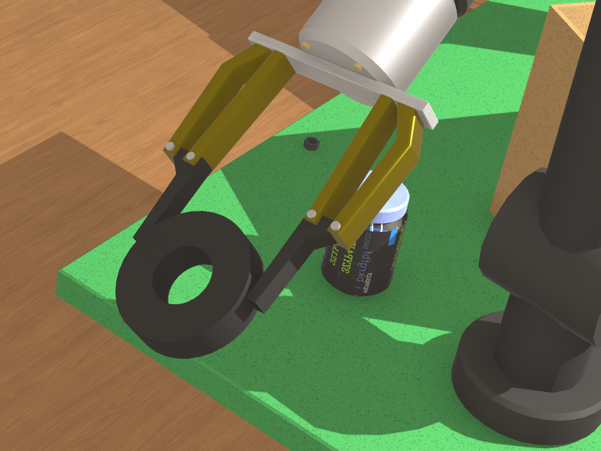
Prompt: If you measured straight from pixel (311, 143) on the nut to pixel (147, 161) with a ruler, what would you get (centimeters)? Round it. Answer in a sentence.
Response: The direct distance between pixel (311, 143) on the nut and pixel (147, 161) works out to 140cm.

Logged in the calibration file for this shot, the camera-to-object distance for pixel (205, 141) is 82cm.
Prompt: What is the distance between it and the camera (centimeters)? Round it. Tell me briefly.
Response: Pixel (205, 141) is at a depth of 82cm.

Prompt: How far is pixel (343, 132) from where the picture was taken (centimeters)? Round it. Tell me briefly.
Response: The camera is separated from pixel (343, 132) by 155cm.

